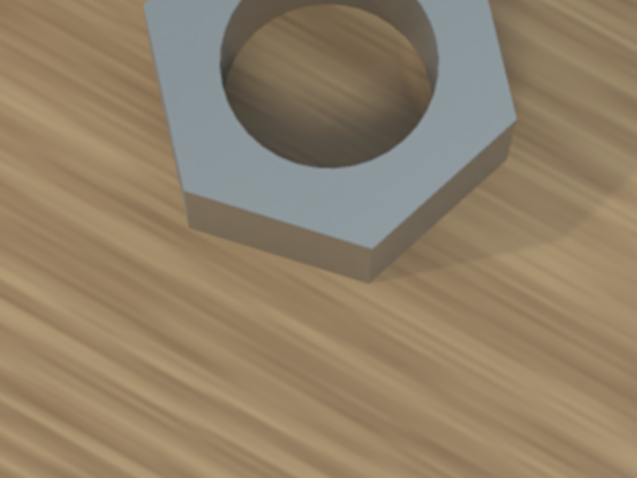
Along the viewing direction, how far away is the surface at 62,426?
Its depth is about 43.7 cm.
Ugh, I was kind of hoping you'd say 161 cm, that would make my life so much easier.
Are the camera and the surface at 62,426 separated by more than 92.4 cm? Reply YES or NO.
NO.
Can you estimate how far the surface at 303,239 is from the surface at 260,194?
approx 0.9 cm
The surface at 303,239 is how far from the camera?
It's roughly 42.8 cm from the lens.
